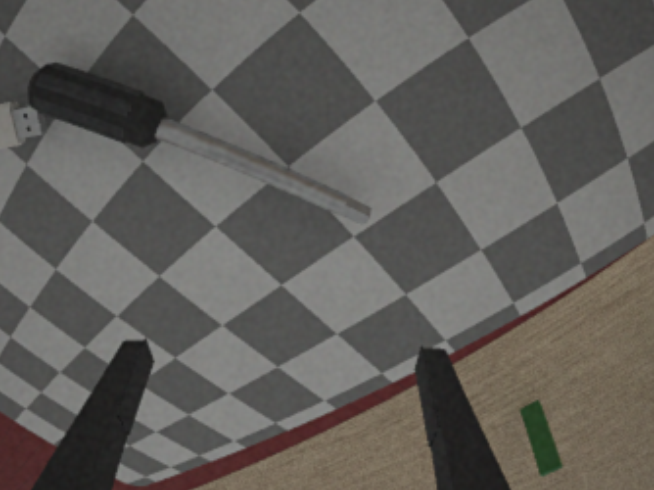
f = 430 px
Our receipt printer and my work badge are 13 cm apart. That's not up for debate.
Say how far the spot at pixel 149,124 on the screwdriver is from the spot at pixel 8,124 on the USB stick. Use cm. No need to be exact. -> 6
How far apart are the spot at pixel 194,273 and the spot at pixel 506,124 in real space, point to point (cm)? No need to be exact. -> 14
